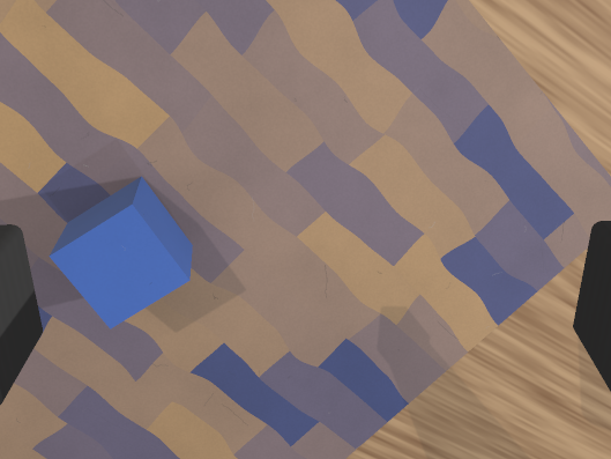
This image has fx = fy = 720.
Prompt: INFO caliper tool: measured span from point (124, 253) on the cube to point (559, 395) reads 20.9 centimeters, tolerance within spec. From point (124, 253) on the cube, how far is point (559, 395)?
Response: 20.9 centimeters

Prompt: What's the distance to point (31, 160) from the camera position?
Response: 26.2 centimeters

